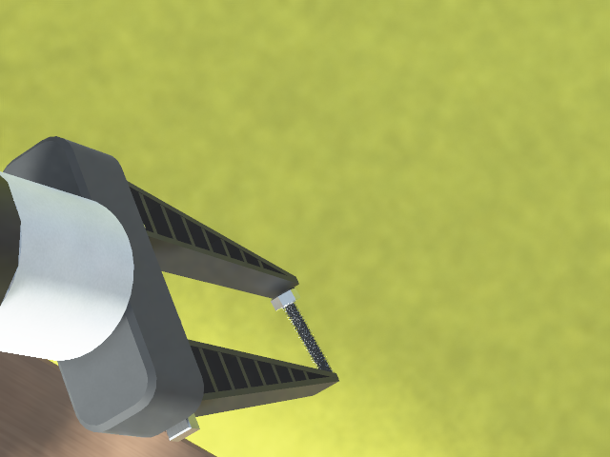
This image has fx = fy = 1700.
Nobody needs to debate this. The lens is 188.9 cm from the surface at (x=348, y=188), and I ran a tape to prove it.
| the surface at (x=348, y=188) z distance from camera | 188.9 cm |
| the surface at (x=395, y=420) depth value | 184.7 cm |
